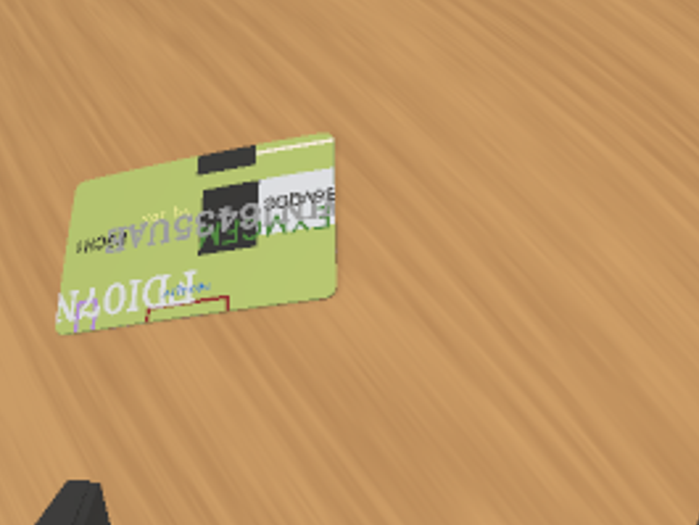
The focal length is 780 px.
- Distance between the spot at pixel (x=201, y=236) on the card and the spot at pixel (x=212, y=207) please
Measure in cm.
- About 1 centimeter
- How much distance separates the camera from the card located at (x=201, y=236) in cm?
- About 22.1 centimeters
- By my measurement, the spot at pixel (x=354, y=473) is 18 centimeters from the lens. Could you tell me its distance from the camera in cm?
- 18 centimeters
